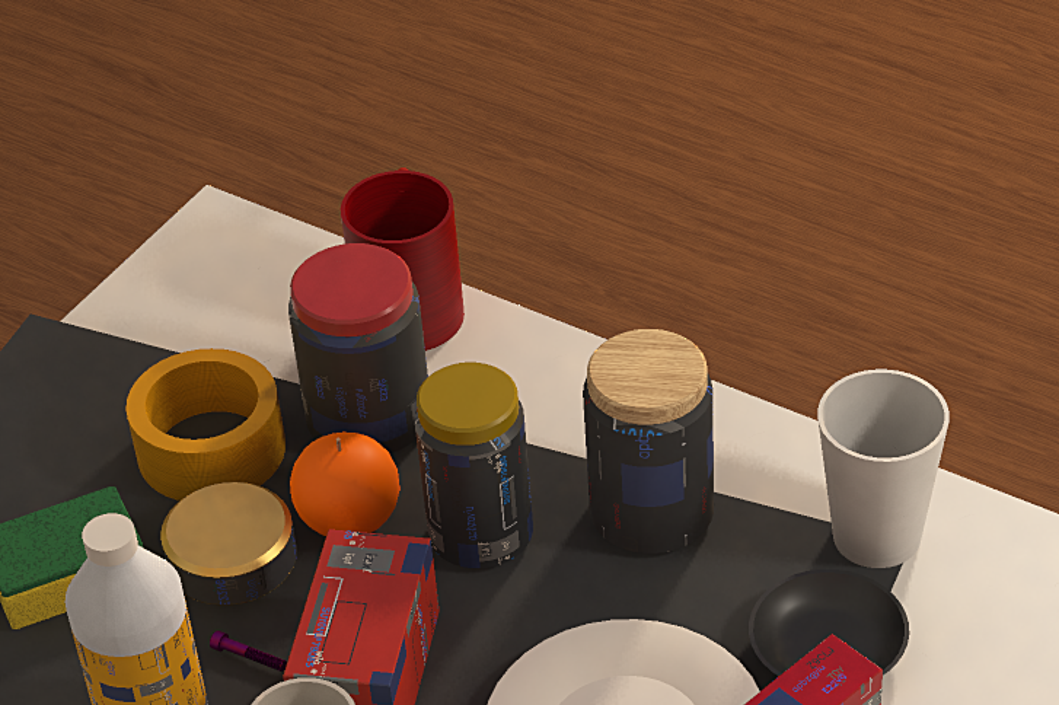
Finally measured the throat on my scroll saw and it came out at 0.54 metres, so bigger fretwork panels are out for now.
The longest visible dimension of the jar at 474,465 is 0.14 metres.
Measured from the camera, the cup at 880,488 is 1.73 metres away.
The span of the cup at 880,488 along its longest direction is 0.13 metres.
